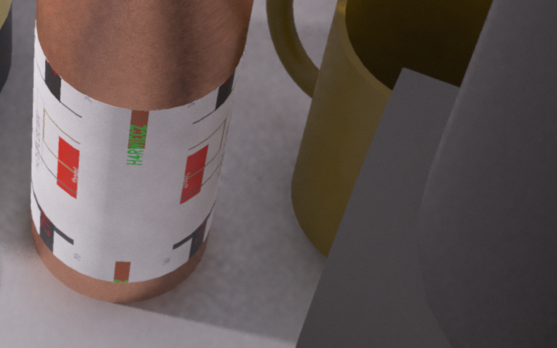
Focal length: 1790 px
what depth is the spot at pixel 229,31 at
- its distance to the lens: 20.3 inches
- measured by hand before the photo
20.3 inches
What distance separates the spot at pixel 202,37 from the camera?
roughly 20 inches
